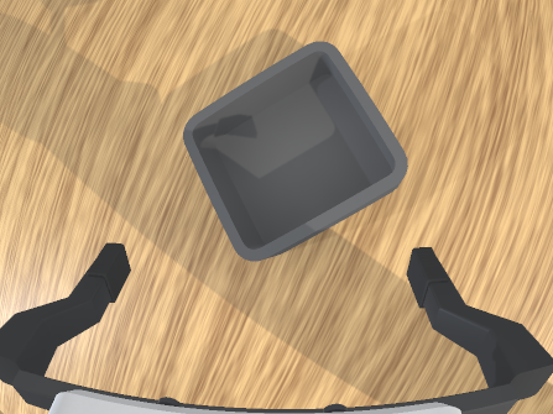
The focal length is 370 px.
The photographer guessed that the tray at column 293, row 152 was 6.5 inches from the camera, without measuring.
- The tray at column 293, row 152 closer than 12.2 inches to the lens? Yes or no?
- Yes
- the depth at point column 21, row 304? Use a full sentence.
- Point column 21, row 304 is at a depth of 12.3 inches.
